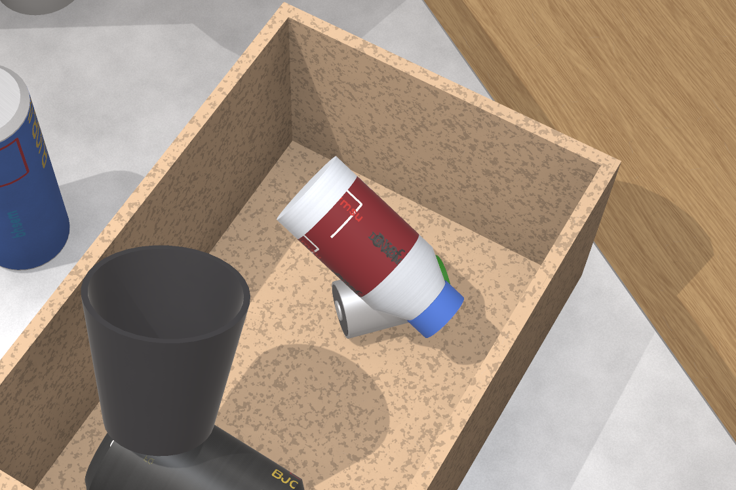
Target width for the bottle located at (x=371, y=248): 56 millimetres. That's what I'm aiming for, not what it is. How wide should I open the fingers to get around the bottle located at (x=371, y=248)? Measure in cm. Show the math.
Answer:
Distance from the camera ≈ 71.0 cm
Opposite edges: (346, 285), (406, 222)
Size in the image = √((406 − 346)² + (285 − 222)²) = 87 px
Focal length ≈ 1360 px
True size = distance from the camera × size in the image ÷ focal length = 71.0 × 87 ÷ 1360 = 4.5 cm
